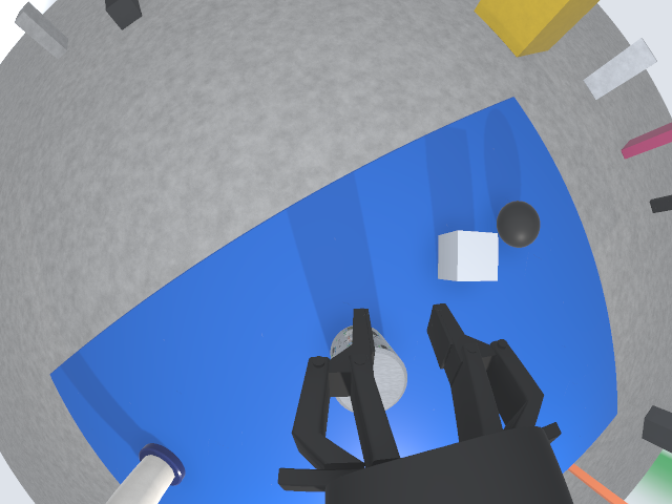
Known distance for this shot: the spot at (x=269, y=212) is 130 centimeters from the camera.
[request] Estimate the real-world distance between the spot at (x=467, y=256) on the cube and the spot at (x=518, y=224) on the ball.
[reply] Approximately 11.9 centimeters.
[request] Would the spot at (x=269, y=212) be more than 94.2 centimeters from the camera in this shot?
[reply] Yep.
